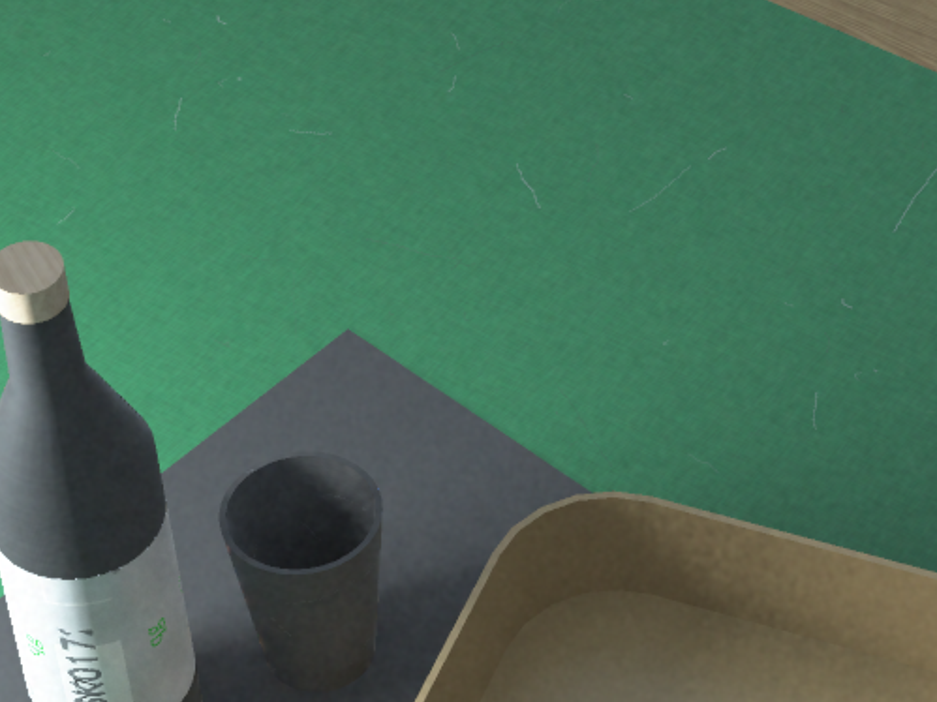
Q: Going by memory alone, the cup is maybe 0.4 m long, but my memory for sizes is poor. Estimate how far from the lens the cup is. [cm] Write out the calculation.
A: Real size ~ 11.1 cm
Edge pixels: (301, 451), (301, 689)
Size in pixels = 689 - 451 = 238 px
Focal length ~ 3850 px
Distance = focal length * real size / size in pixels = 3850 * 11.1 / 238 = 179.6 cm
